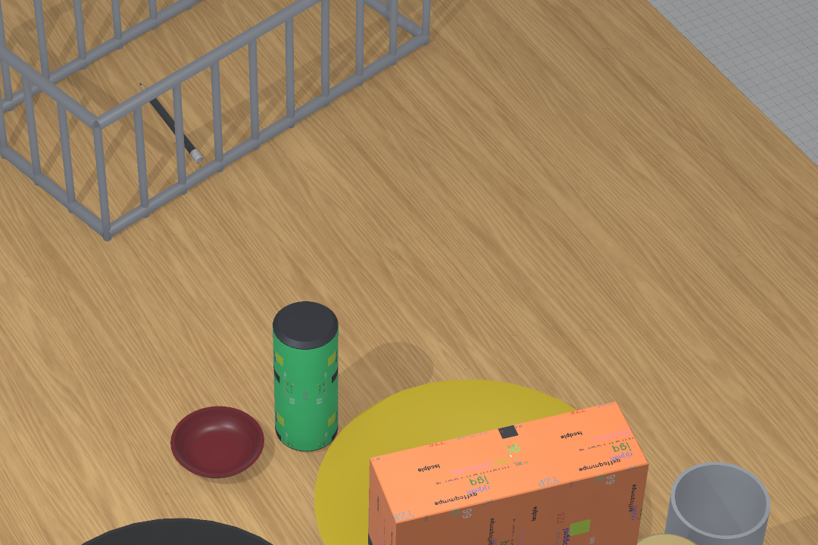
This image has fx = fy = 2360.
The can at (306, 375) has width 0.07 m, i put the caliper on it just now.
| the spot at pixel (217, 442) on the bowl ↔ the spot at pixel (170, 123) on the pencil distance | 0.54 m. |
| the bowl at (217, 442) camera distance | 2.67 m. |
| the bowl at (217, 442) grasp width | 0.1 m. |
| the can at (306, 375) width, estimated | 0.07 m. |
